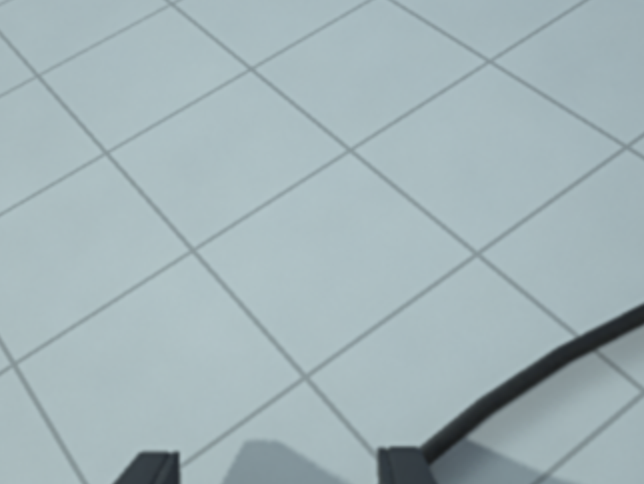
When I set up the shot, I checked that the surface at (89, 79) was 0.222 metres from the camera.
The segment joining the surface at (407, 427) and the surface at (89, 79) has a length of 0.131 metres.
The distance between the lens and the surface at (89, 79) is 0.222 metres.
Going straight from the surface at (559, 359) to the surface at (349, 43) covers 0.104 metres.
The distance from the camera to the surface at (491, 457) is 0.136 metres.
